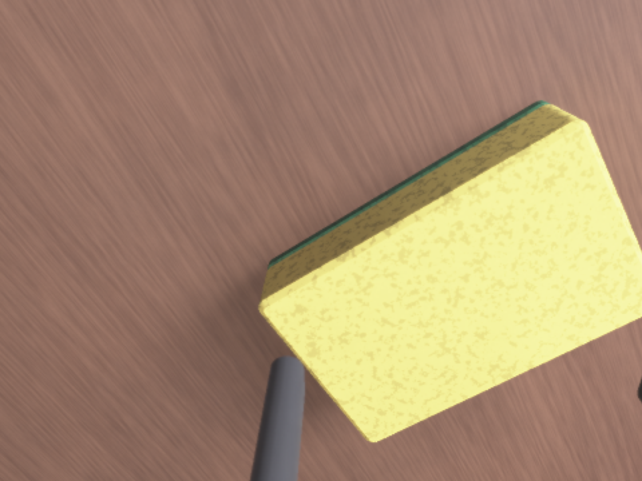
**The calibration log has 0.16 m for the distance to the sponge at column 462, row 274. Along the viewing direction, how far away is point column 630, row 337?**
It's 0.206 m away.

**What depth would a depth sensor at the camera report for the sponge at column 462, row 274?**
The depth is 0.16 m.

